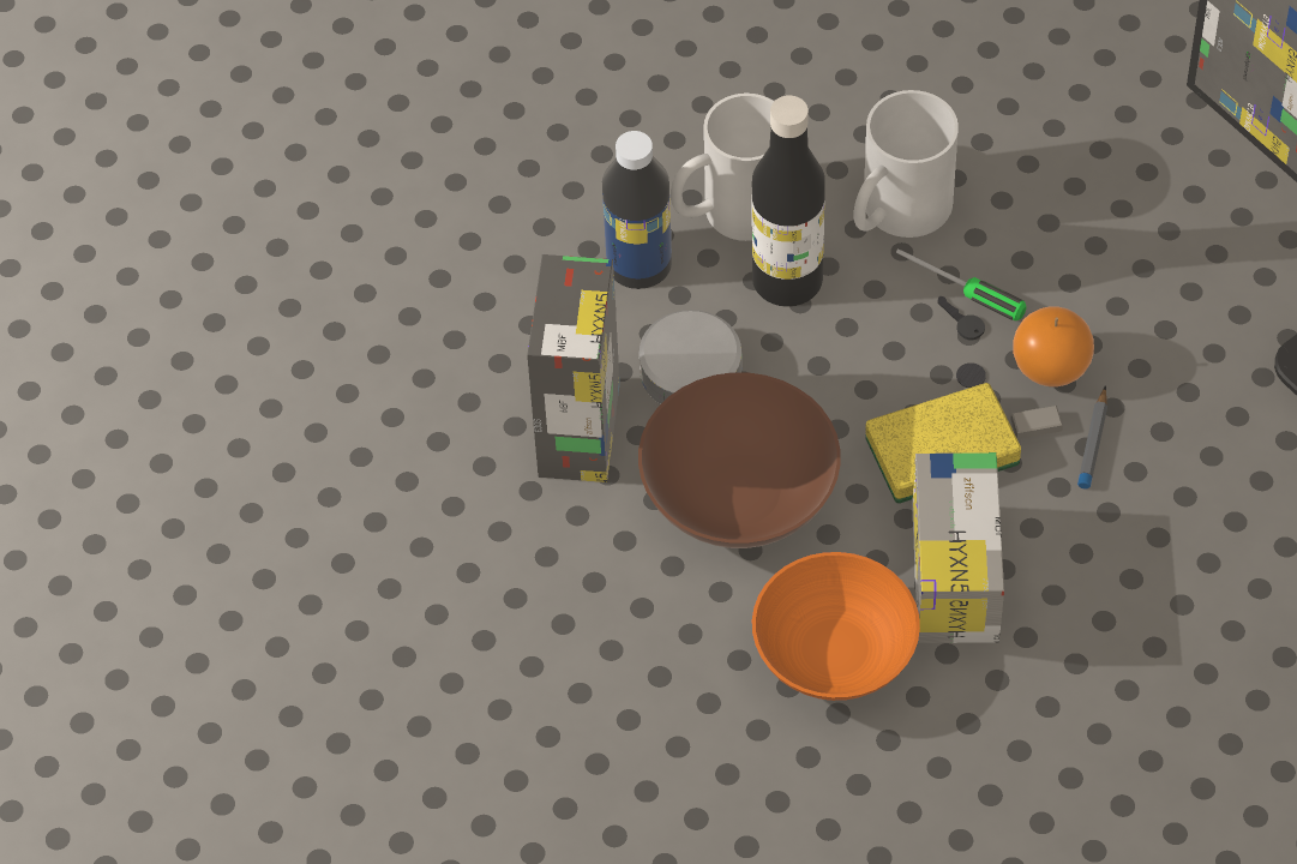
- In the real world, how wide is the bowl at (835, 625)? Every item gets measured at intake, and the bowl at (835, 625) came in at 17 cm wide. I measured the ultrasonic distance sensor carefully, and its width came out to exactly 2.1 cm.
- 17 cm.
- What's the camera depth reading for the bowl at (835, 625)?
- 393 cm.
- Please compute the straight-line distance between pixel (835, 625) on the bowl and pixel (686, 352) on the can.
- 35 cm.
